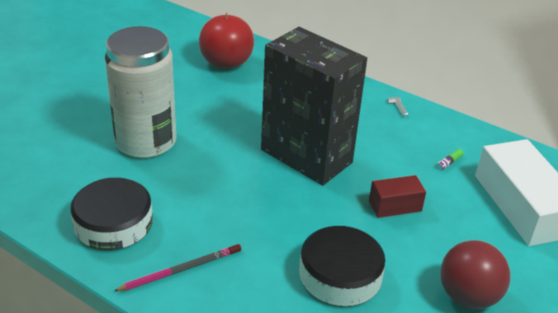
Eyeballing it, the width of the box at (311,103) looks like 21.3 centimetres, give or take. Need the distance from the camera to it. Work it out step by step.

Real size ≈ 11.4 cm
Edges: (262, 99), (359, 112)
Size in the image = √((359 − 262)² + (112 − 99)²) = 98 px
Focal length ≈ 730 px
Depth = focal length × real size / size in the image = 730 × 11.4 / 98 = 84.9 cm
